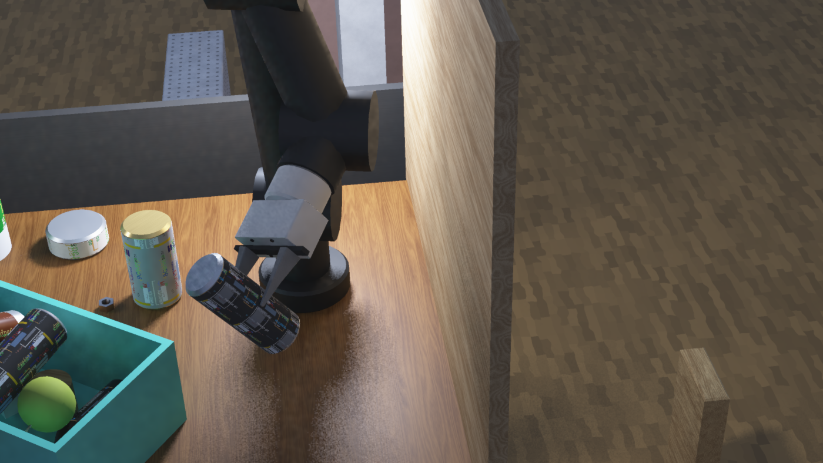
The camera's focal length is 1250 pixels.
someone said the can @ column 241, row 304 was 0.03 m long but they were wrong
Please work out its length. Roughly 0.14 m.
